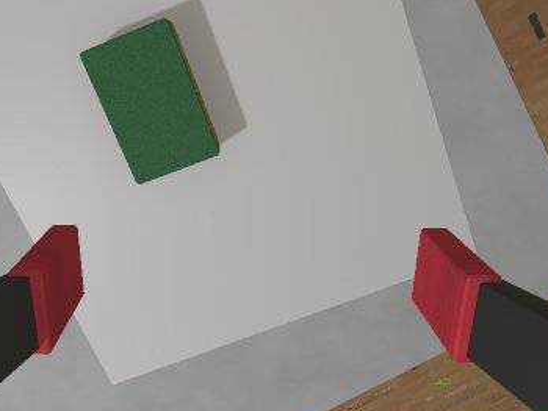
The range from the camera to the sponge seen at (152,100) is 34.5 cm.
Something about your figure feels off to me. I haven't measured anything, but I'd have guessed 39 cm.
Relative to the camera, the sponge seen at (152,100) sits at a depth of 34.5 cm.
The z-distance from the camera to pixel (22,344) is 10 cm.
